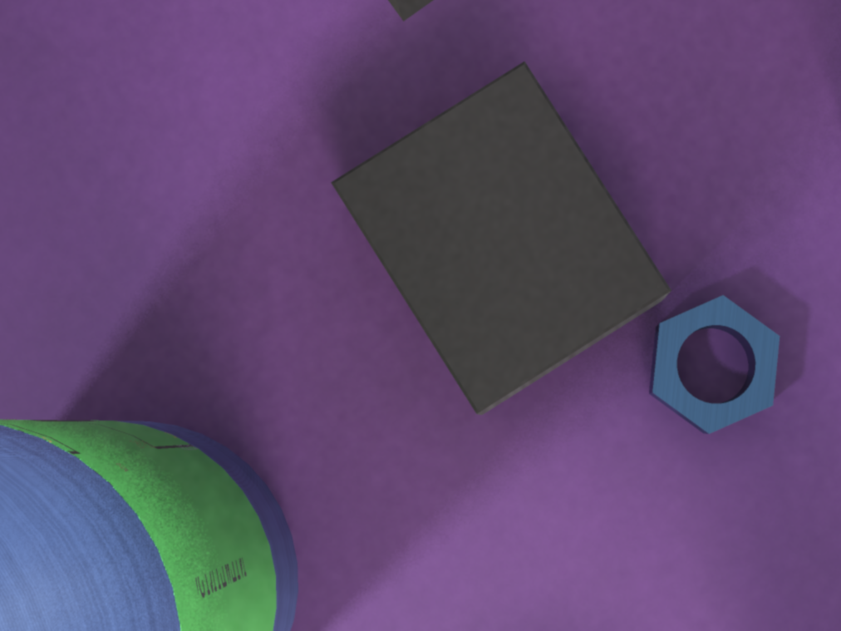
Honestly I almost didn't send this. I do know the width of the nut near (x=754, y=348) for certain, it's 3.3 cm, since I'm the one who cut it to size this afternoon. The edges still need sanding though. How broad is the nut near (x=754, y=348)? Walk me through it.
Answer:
True size ≈ 3.3 cm (given)
There's nothing to calculate: the width is 3.3 cm.
